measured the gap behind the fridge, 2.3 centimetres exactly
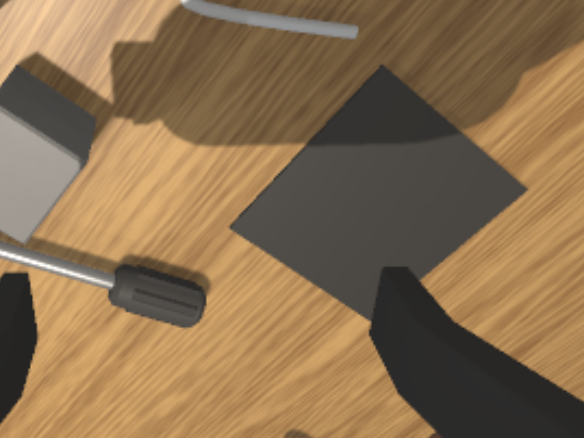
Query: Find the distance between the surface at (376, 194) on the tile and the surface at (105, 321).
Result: about 16.4 centimetres
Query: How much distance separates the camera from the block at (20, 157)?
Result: about 20.1 centimetres
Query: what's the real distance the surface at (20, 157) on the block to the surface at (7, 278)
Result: about 8.7 centimetres
